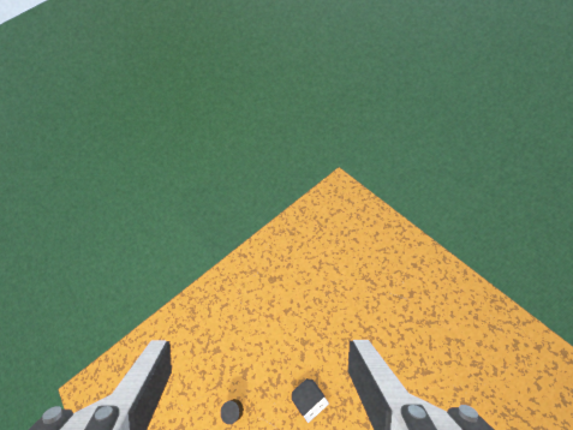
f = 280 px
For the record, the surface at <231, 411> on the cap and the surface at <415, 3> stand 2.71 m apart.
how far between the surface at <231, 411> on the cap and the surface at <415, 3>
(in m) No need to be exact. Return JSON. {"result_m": 2.71}
